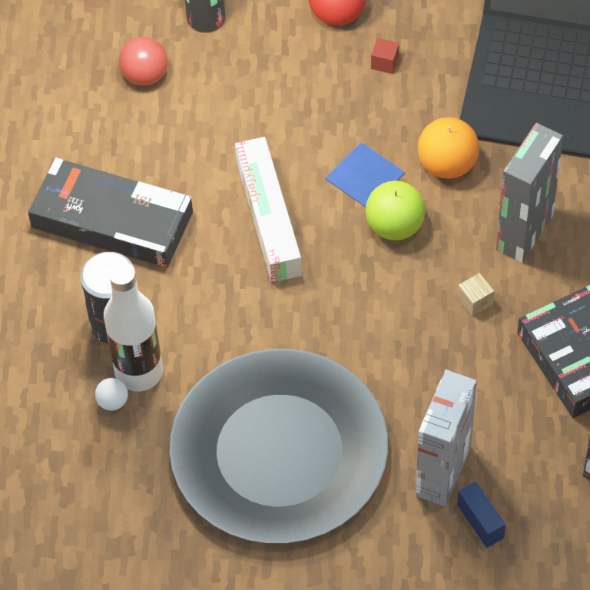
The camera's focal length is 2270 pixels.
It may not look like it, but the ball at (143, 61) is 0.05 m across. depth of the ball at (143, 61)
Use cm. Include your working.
Actual size ≈ 5.0 cm (your figure)
Opposite edges: (119, 61), (167, 61)
Size in pixels = 167 − 119 = 48 px
Distance = focal length × actual size ÷ size in pixels = 2270 × 5.0 ÷ 48 = 236.5 cm
